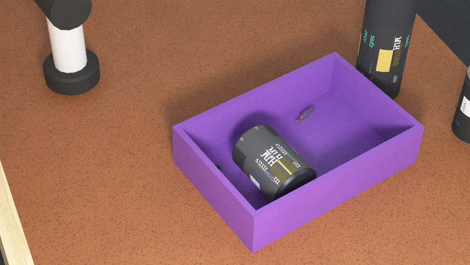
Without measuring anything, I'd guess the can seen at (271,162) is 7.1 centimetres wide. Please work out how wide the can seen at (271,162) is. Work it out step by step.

Depth: about 118.6 cm
Edges: (252, 181), (290, 146)
Size in pixels = sqrt((290 - 252)^2 + (181 - 146)^2) = 52 px
Focal length: about 850 px
True size = depth * size in pixels / focal length = 118.6 * 52 / 850 = 7.3 cm
